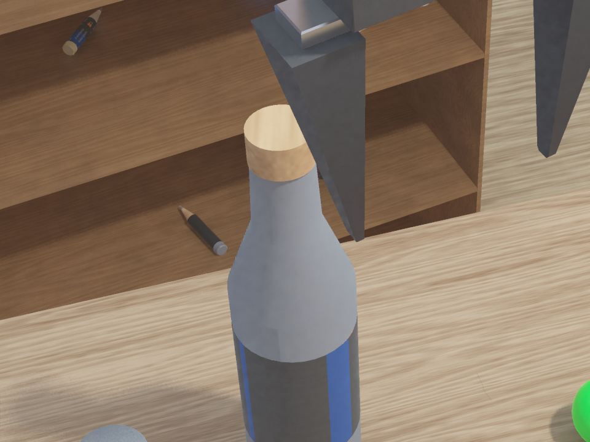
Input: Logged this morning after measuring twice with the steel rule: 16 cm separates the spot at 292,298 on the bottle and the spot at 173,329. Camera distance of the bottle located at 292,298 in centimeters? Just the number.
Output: 46.4
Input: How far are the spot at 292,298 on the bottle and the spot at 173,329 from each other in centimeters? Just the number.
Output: 16
